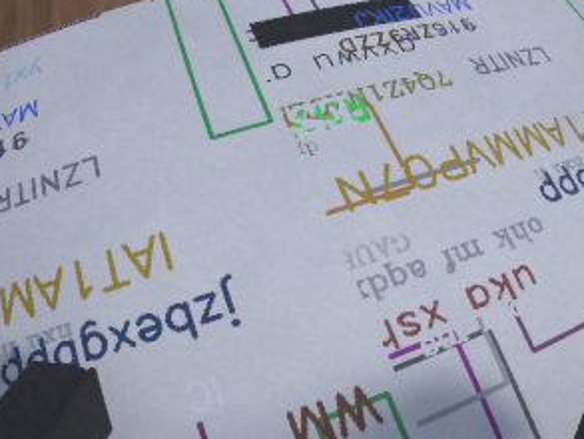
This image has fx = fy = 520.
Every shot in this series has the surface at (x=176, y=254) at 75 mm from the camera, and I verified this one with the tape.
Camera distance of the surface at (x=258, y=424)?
64 mm.
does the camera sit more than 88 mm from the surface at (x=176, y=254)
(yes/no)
No.
